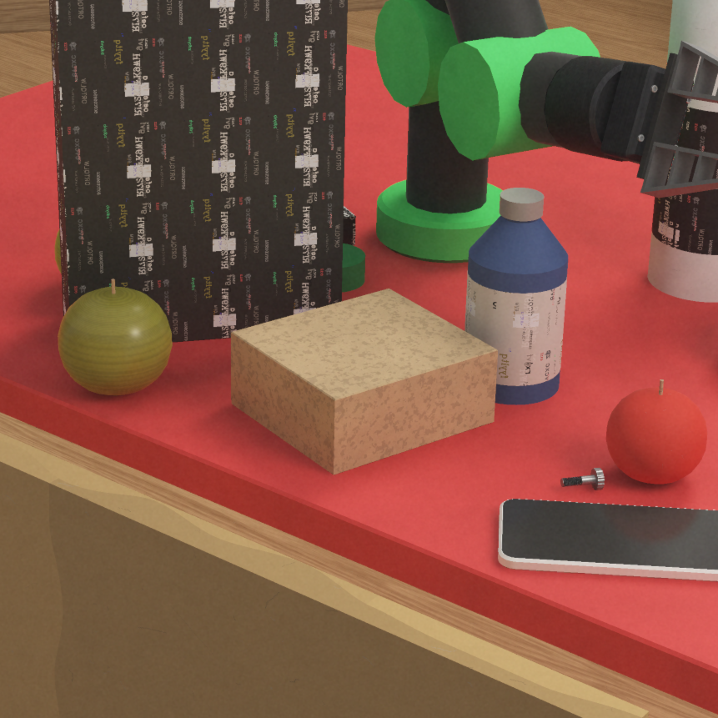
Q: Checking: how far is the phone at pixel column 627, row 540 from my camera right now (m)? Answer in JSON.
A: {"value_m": 1.25}
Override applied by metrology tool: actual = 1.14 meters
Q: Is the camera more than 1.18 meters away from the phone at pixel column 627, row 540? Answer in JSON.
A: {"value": false}
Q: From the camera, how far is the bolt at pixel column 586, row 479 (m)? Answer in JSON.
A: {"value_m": 1.2}
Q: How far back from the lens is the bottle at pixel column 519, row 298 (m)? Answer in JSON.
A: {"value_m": 1.27}
